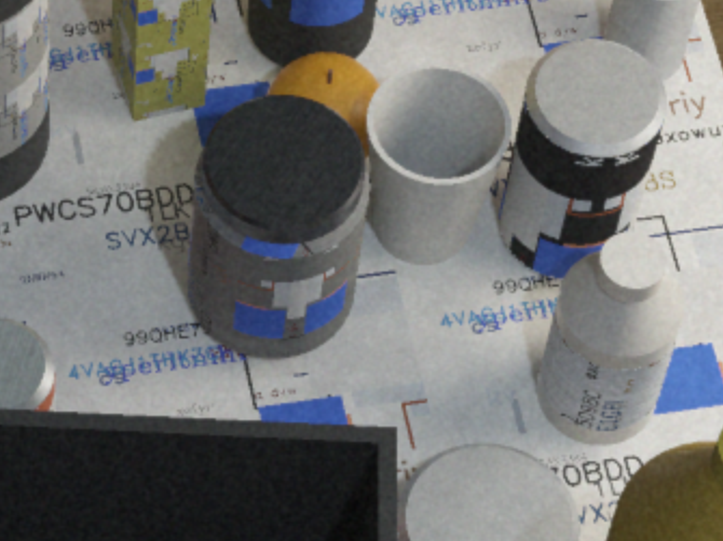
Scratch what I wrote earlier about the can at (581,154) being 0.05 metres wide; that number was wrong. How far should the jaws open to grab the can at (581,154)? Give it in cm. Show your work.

Distance ≈ 164.9 cm
Opposite edges: (514, 142), (648, 176)
Size in the image = √((648 − 514)² + (176 − 142)²) = 138 px
Focal length ≈ 3500 px
Real size = distance × size in the image / focal length = 164.9 × 138 / 3500 = 6.5 cm
